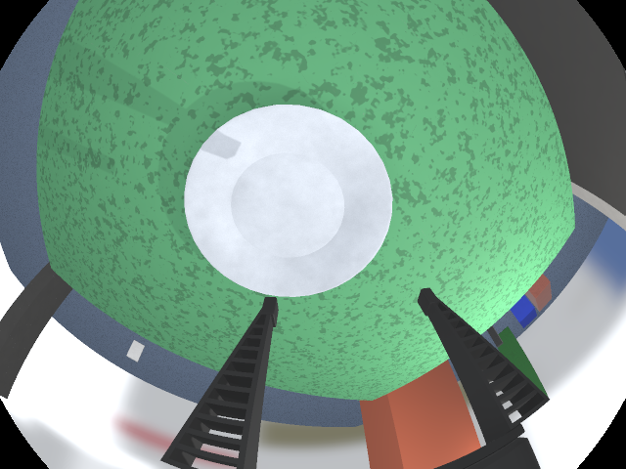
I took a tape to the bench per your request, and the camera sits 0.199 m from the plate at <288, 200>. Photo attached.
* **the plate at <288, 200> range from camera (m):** 0.199
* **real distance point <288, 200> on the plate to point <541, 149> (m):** 0.355
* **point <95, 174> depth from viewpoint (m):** 0.166
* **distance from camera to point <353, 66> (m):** 0.143
